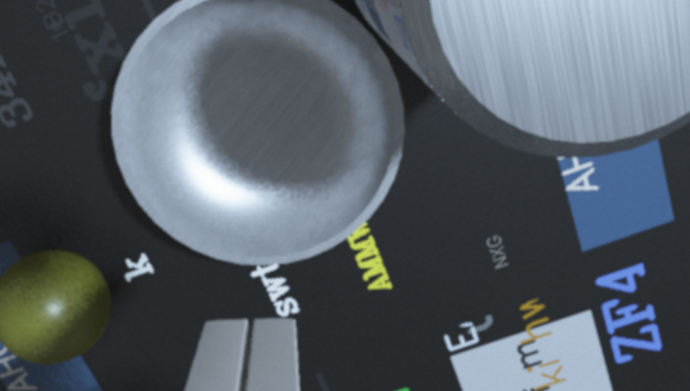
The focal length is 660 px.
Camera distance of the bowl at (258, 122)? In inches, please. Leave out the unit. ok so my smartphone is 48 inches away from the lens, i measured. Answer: 9
